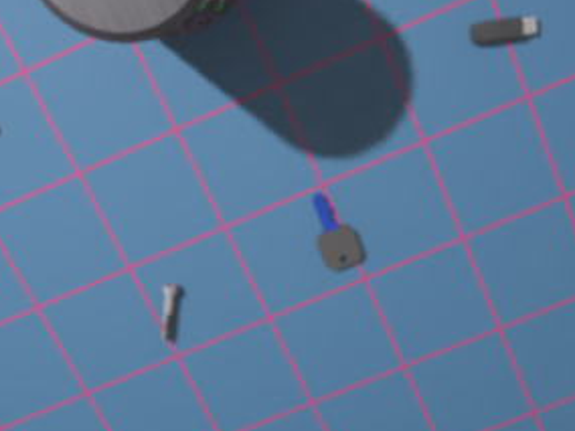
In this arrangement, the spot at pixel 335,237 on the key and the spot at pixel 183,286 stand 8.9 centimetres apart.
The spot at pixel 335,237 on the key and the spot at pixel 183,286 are 8.9 centimetres apart.
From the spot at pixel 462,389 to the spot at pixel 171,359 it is 16.8 centimetres.
